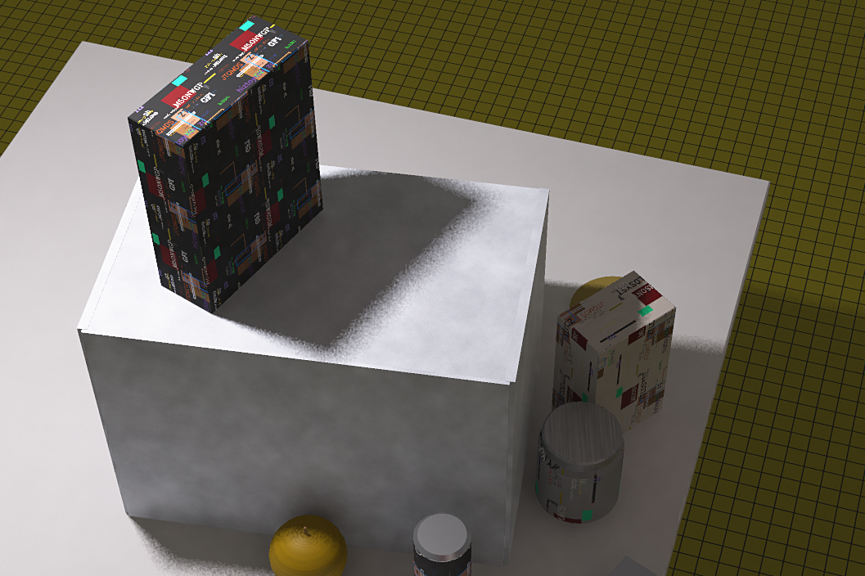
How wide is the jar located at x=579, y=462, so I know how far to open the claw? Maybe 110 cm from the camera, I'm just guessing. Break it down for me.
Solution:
Distance from the camera: about 163.7 cm
Endpoints: (537, 459), (622, 465)
Apparent size = sqrt((622 - 537)^2 + (465 - 459)^2) = 85 px
Focal length: about 1680 px
Physical size = distance from the camera * apparent size / focal length = 163.7 * 85 / 1680 = 8.3 cm
